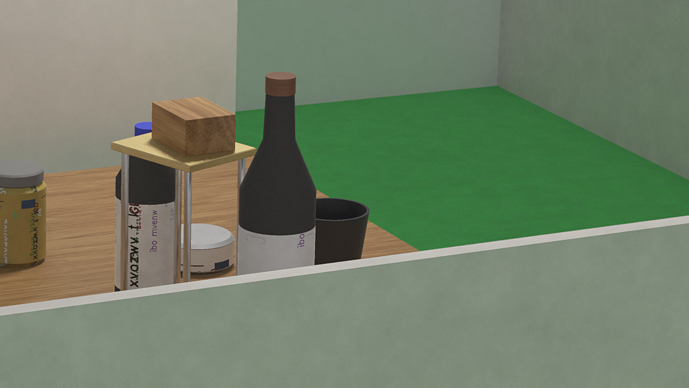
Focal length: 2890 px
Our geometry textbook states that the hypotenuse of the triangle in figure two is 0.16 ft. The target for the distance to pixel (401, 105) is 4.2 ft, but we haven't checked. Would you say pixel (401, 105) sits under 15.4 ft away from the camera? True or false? false
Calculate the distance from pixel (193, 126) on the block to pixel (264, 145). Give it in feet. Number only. 0.4
